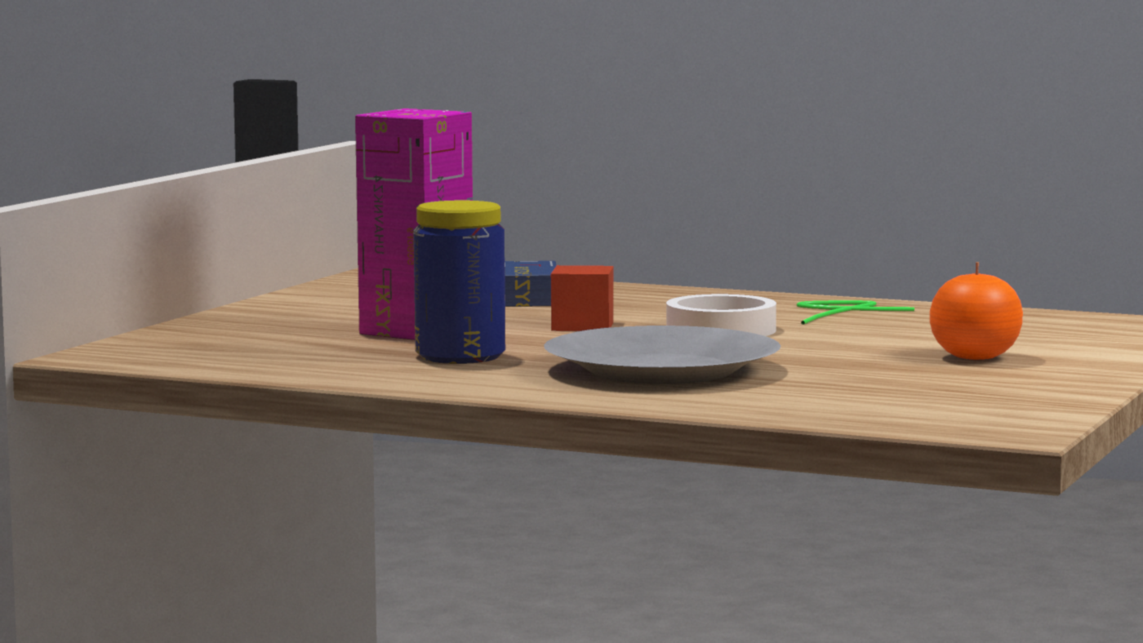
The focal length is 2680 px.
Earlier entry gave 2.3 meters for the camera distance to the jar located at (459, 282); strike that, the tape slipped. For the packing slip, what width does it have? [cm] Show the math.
Depth: about 215.4 cm
Opposite edges: (414, 282), (504, 281)
Size in the image = sqrt((504 - 414)^2 + (282 - 281)^2) = 90 px
Real size = depth * size in the image / focal length = 215.4 * 90 / 2680 = 7.2 cm
